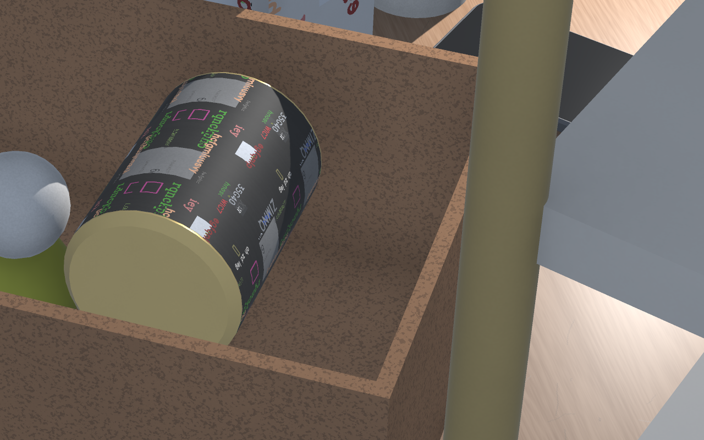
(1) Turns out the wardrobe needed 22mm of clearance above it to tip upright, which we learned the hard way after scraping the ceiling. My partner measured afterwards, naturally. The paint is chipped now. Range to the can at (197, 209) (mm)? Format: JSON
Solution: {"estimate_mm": 813}
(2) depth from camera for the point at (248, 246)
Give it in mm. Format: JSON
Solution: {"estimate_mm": 825}
